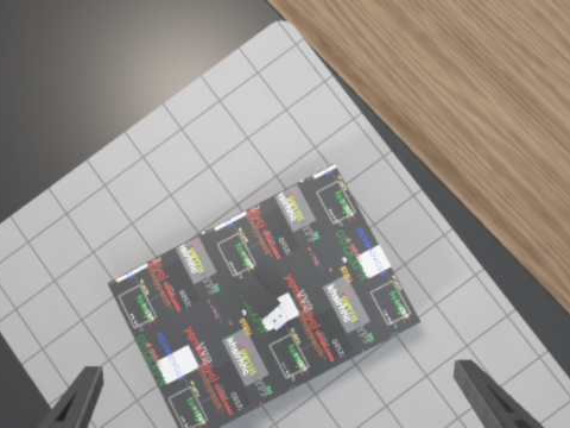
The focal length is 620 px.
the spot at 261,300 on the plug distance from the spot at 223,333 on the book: 38 millimeters
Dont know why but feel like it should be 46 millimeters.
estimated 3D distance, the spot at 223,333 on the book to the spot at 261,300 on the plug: 38 millimeters
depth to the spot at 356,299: 448 millimeters
